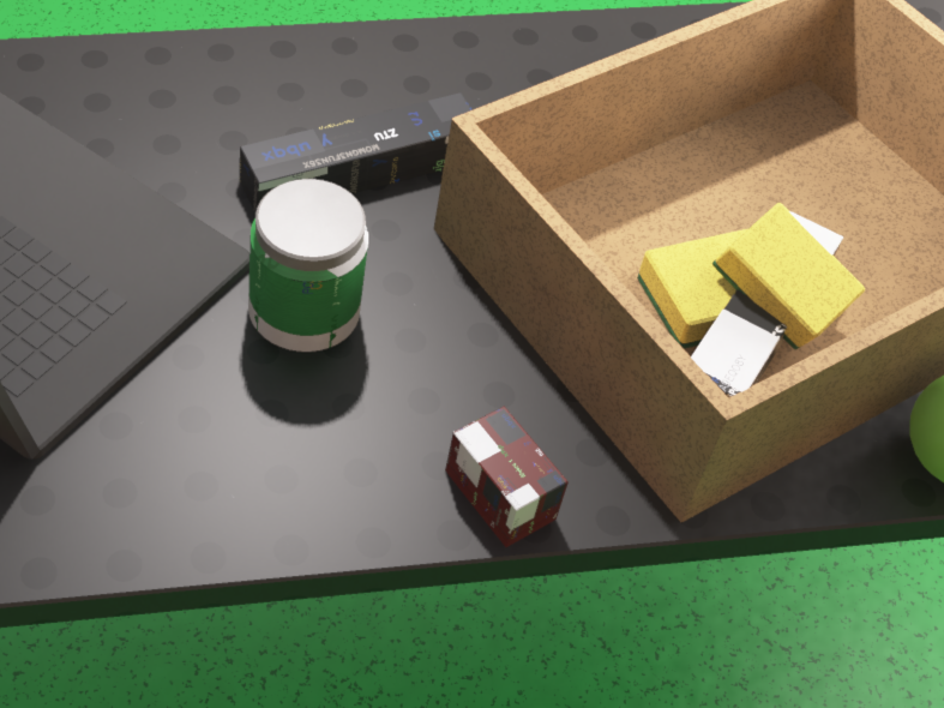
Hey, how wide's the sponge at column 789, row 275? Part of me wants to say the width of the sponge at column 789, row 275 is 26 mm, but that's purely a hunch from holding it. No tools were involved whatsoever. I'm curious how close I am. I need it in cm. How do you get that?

Distance from the camera ≈ 106.9 cm
Endpoints: (745, 232), (832, 321)
Size in pixels = sqrt((832 - 745)^2 + (321 - 232)^2) = 124 px
Focal length ≈ 1510 px
Real size = distance from the camera * size in pixels / focal length = 106.9 * 124 / 1510 = 8.8 cm
